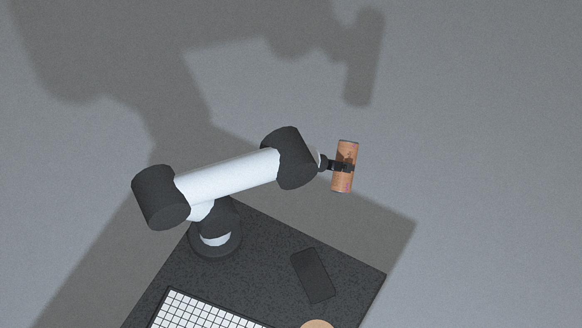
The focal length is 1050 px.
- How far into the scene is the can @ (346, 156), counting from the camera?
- Somewhere near 2.63 meters.
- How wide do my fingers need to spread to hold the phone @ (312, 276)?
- Roughly 0.07 meters.
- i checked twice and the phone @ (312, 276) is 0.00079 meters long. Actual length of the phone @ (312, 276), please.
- Roughly 0.14 meters. The 0.00079 meters figure must have the wrong number or unit.
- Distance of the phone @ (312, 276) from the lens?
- 2.6 meters or so.
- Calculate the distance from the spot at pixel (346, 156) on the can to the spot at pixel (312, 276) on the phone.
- ~0.31 meters
